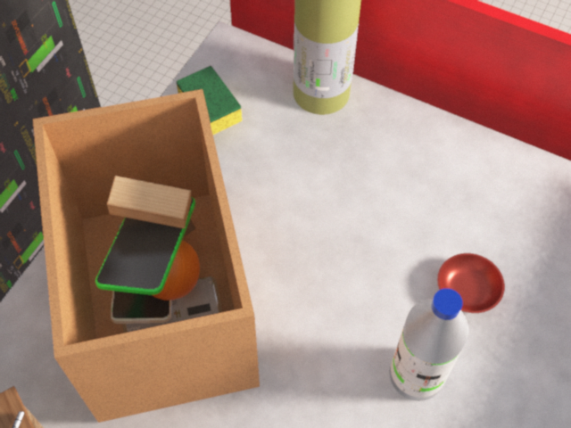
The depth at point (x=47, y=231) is 85.5 centimetres.
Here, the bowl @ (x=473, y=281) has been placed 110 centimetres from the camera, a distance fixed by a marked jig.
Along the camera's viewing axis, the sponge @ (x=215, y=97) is 122 centimetres out.
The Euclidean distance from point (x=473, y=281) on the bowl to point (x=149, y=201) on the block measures 45.8 centimetres.
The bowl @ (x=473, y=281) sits 110 centimetres from the camera.
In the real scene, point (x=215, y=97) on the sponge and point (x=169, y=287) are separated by 37.3 centimetres, point to point.
